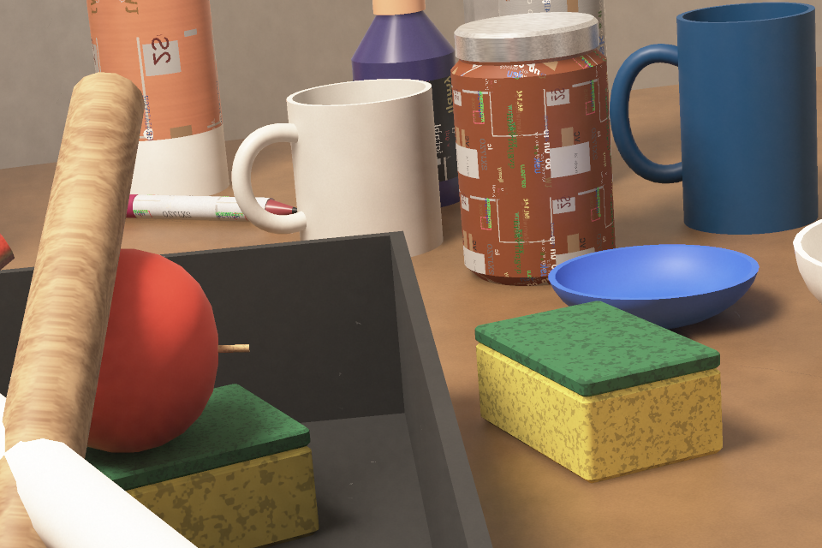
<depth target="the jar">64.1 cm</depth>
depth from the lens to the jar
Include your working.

Distance = 64.1 cm (your figure)
Answer: 64.1 cm
